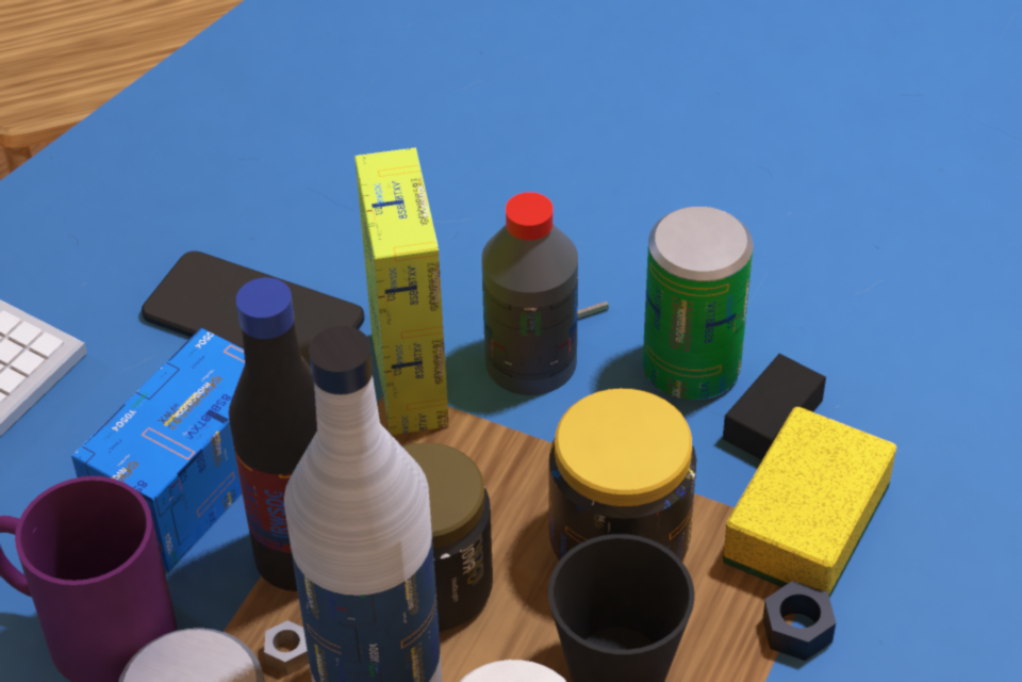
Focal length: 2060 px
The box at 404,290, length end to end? 0.19 m
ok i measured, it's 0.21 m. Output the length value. 0.21 m
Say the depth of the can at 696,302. 1.44 m
